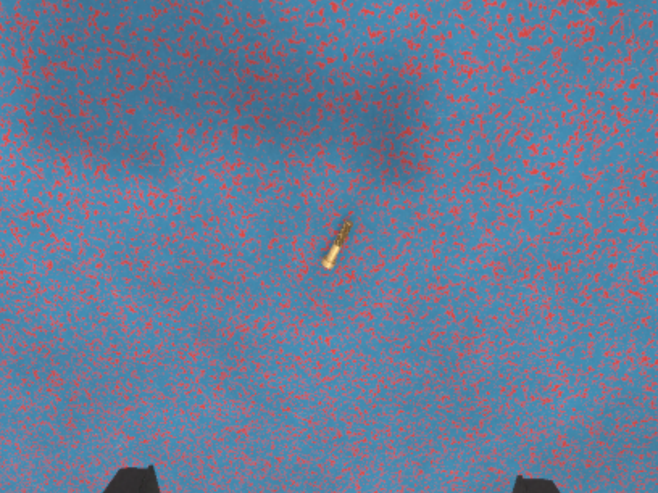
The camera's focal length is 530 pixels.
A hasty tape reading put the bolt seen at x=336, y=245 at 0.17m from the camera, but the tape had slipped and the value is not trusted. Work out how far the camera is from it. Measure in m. 0.23m
